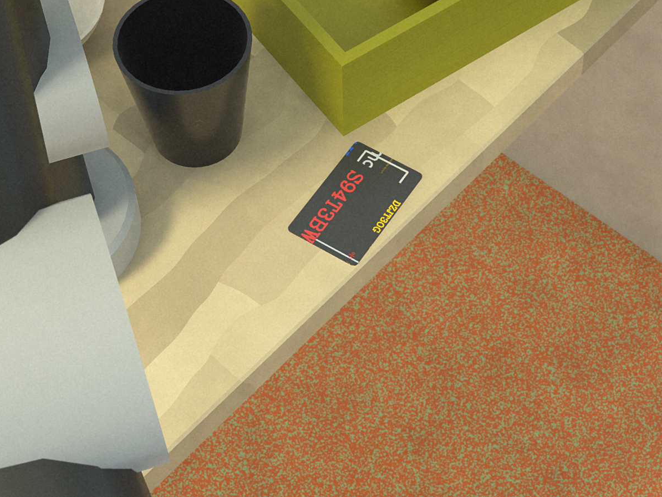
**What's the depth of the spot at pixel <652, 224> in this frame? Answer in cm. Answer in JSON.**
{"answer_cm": 182.2}

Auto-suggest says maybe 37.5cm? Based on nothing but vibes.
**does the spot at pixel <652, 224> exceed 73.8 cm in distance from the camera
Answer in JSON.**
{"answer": true}

